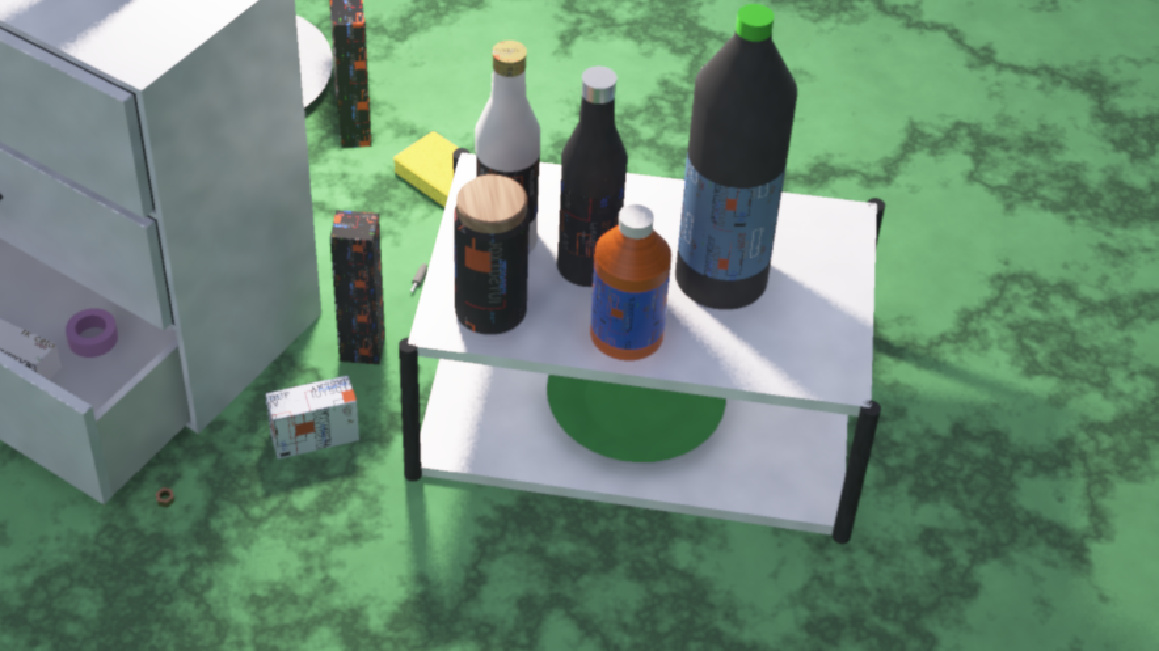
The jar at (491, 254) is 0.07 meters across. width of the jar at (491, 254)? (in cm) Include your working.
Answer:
Physical span ≈ 7.0 cm (your figure)
No estimate is needed, so the answer is 7.0 cm.
